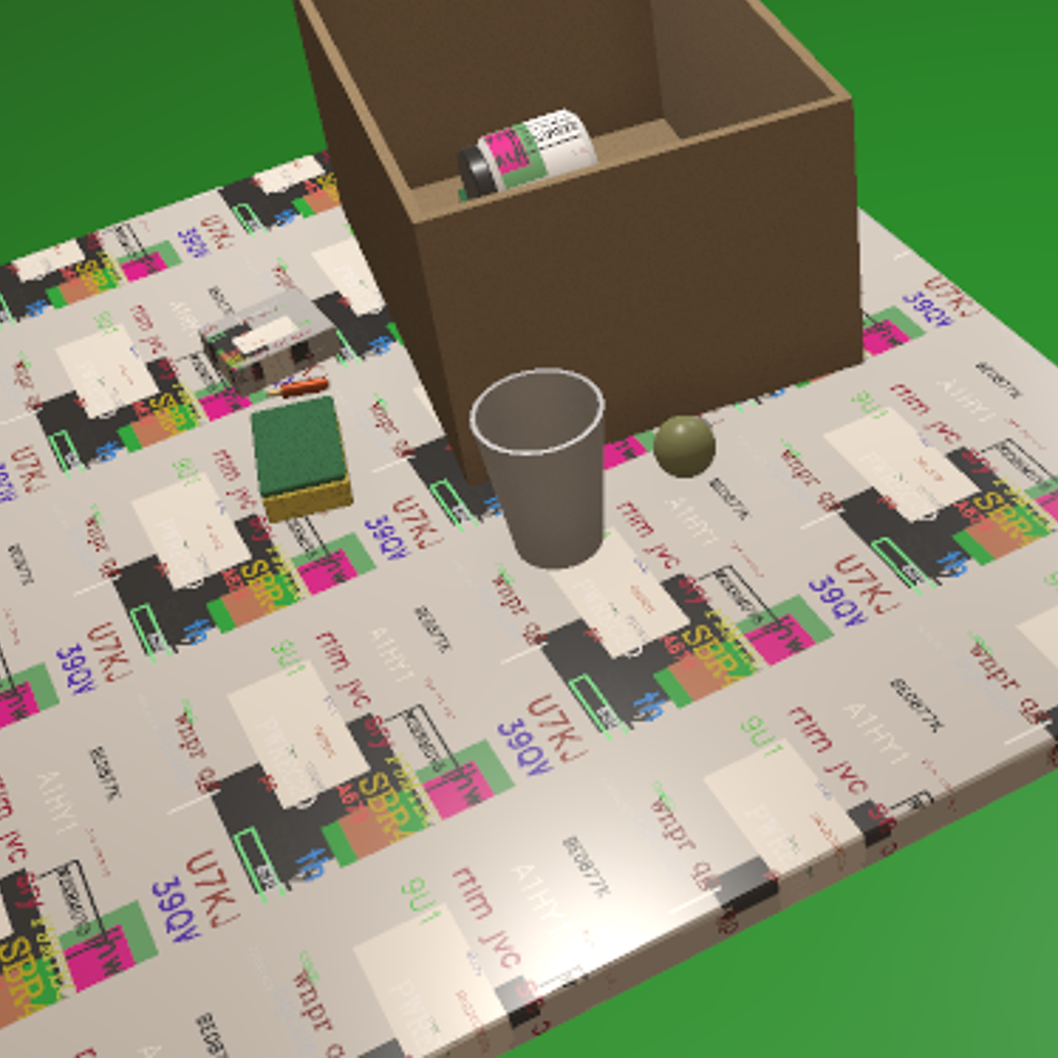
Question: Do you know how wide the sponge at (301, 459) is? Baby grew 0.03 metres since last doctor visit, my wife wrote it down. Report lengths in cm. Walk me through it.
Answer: Distance from the camera ≈ 134.7 cm
Edge pixels: (258, 468), (344, 450)
Size in the image = √((344 - 258)² + (468 - 450)²) = 88 px
Focal length ≈ 1940 px
Physical size = distance from the camera · size in the image / focal length = 134.7 · 88 / 1940 = 6.1 cm
